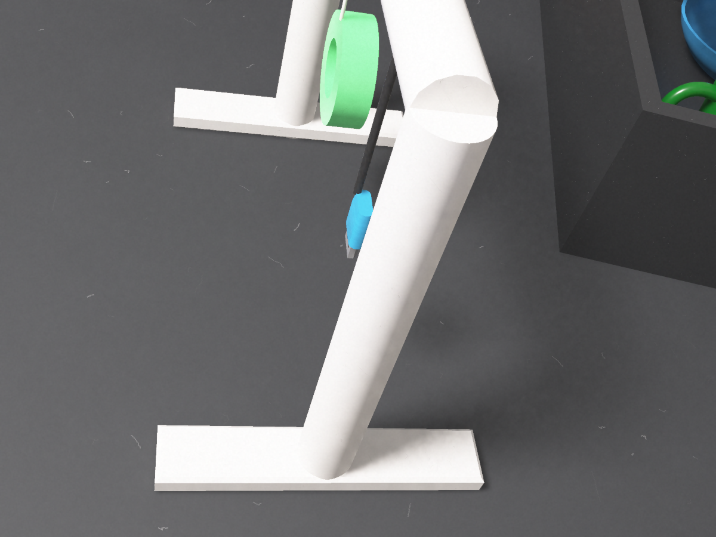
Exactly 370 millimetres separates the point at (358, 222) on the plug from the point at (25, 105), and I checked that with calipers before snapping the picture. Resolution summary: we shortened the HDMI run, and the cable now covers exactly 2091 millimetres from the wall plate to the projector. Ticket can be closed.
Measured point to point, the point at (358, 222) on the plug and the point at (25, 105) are 370 millimetres apart.
